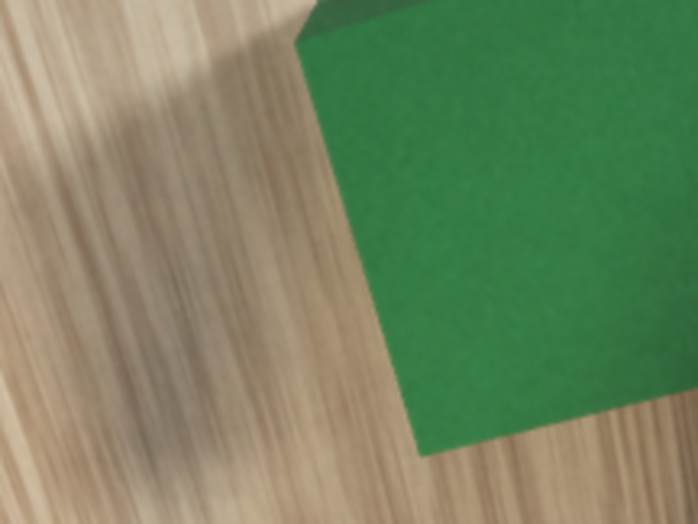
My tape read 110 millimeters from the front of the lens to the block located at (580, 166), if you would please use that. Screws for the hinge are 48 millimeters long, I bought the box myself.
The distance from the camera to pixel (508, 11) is 106 millimeters.
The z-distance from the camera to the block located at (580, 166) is 110 millimeters.
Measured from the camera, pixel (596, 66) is 107 millimeters away.
